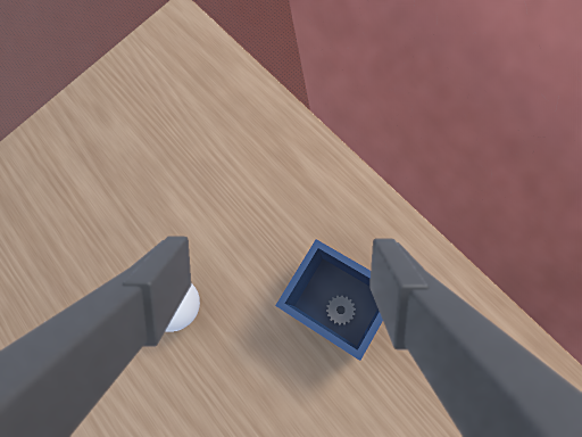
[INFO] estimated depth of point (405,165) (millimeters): 997
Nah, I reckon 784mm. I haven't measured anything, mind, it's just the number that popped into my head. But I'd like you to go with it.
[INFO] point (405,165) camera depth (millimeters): 997
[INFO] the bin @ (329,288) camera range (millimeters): 493
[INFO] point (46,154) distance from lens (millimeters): 610
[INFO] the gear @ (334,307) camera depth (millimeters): 477
